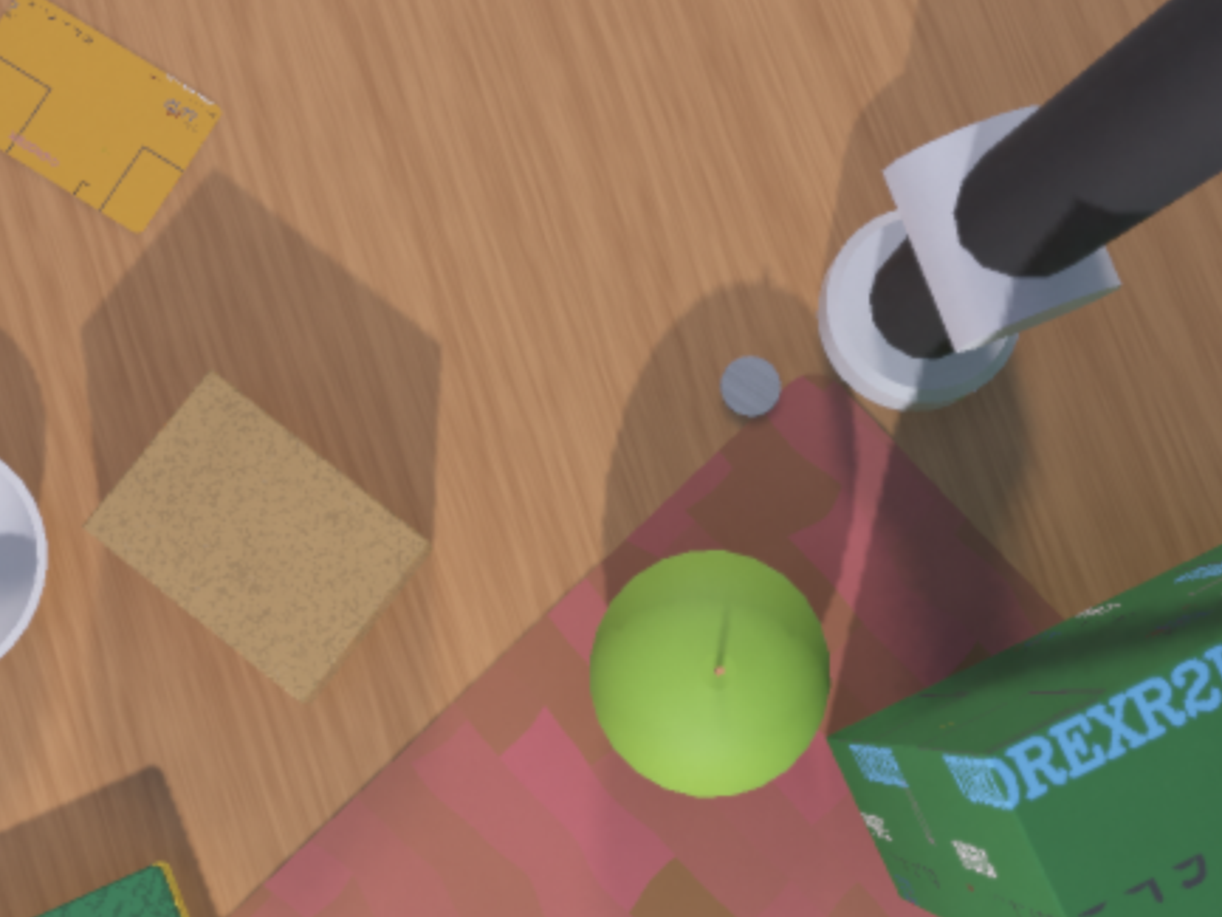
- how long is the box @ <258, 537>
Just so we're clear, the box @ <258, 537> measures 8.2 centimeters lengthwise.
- 8.2 centimeters
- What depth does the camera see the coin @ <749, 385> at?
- 78.8 centimeters
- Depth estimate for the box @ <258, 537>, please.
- 73.5 centimeters
